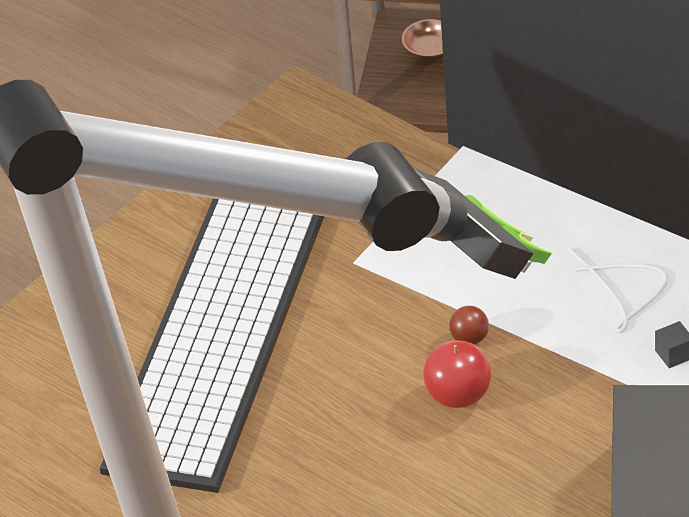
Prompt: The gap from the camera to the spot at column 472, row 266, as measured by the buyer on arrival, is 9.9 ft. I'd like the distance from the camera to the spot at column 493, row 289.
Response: approx. 9.8 ft

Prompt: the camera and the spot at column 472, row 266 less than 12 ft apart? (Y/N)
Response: Y

